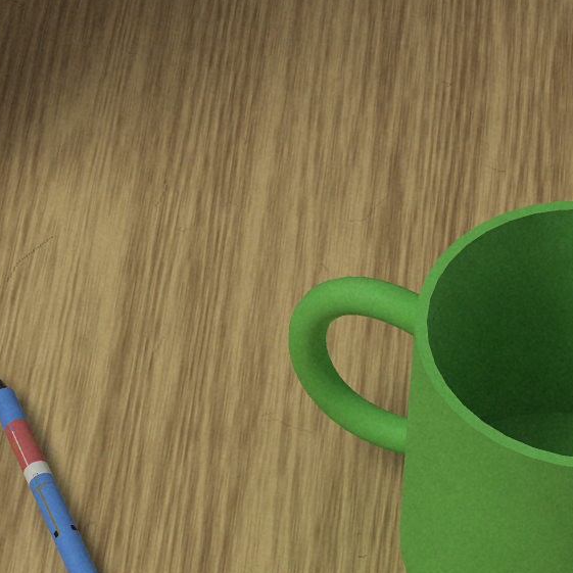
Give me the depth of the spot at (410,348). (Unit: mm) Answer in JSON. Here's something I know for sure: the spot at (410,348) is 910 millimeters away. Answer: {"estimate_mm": 910}
